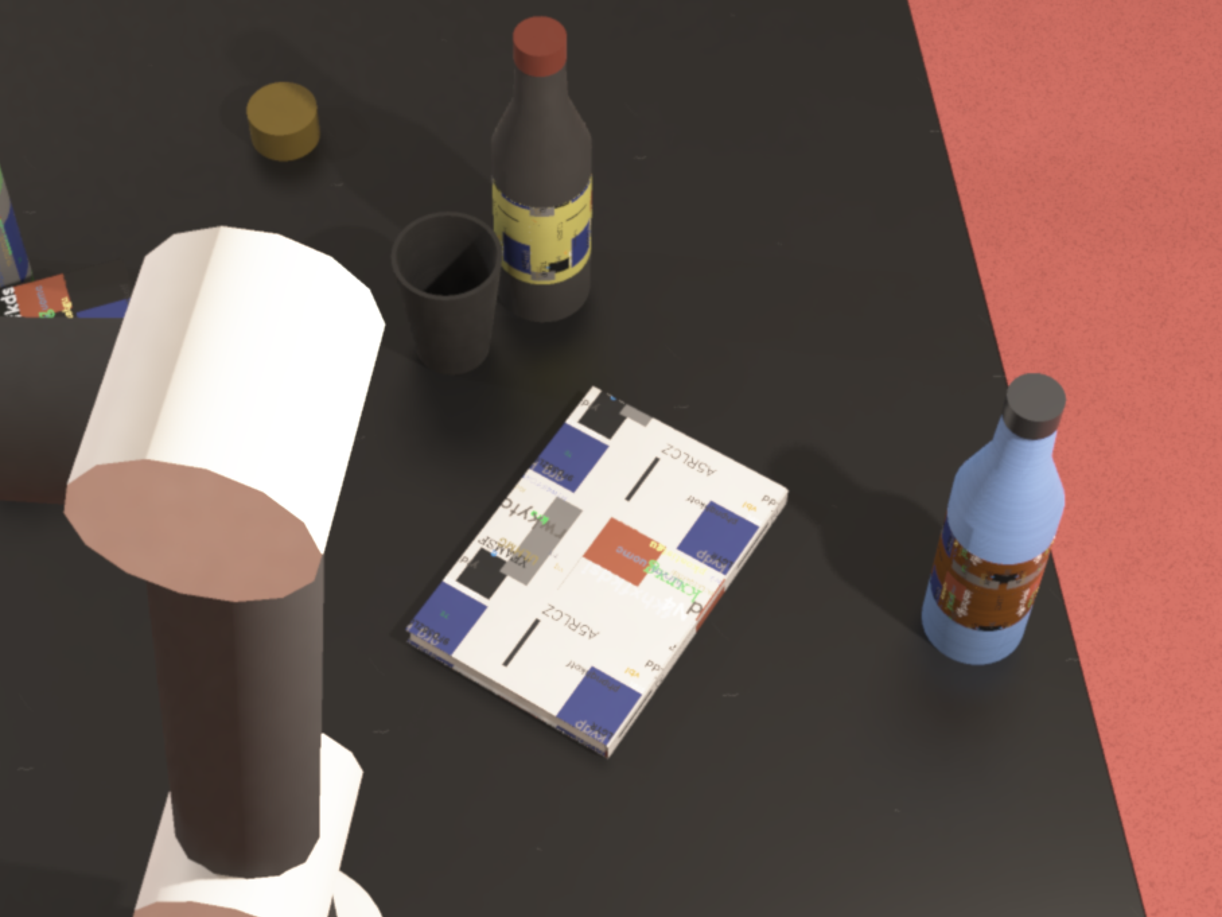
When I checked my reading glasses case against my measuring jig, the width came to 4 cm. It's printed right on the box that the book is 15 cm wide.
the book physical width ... 15 cm
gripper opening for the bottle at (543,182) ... 6 cm
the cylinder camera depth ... 169 cm
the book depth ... 151 cm
